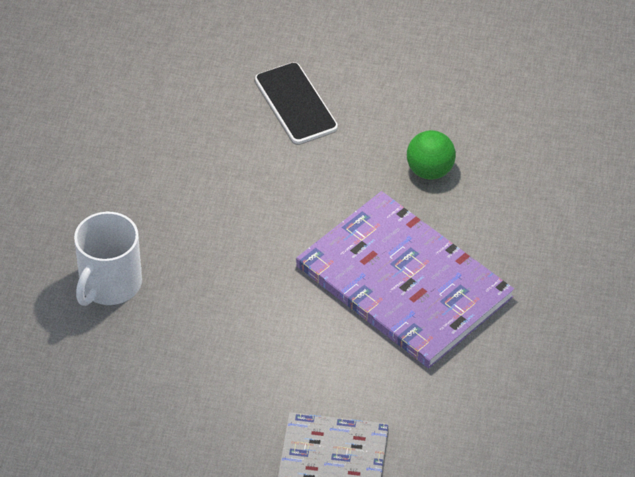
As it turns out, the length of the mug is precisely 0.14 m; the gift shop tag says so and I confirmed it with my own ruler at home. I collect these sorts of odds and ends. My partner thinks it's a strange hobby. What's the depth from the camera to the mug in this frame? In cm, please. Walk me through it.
True size = 14.0 cm (given)
Opposite edges: (106, 212), (109, 304)
Size in the image = sqrt((109 - 106)**2 + (304 - 212)**2) = 92 px
Focal length ~ 2290 px
Depth = focal length * true size / size in the image = 2290 * 14.0 / 92 = 348.5 cm
